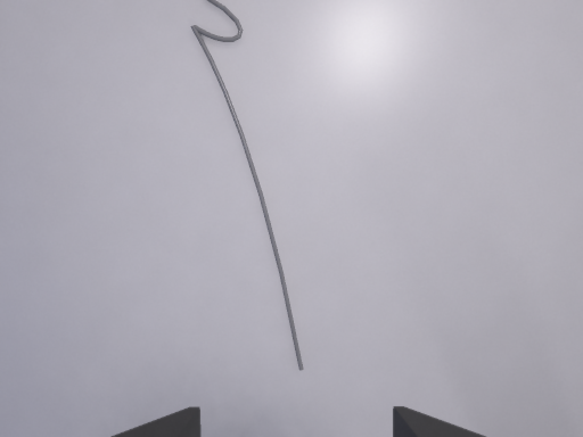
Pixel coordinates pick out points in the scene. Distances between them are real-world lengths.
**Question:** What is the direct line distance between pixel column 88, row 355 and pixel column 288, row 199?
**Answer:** approx 24 cm

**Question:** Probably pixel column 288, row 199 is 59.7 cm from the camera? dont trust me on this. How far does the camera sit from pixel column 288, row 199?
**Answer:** About 33.6 cm.

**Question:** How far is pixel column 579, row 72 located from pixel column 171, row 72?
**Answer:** approx 35.3 cm

